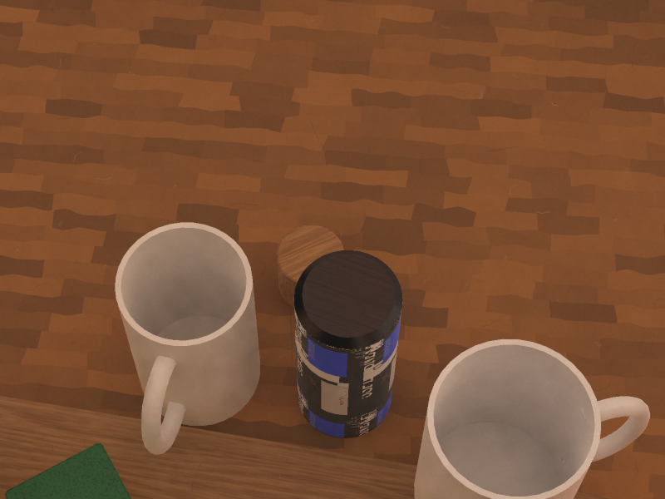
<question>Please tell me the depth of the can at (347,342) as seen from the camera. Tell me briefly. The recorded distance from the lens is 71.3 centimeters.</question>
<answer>Depth: 71.3 centimeters.</answer>
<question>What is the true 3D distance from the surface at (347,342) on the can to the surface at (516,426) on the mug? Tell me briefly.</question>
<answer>I get 15.6 centimeters.</answer>
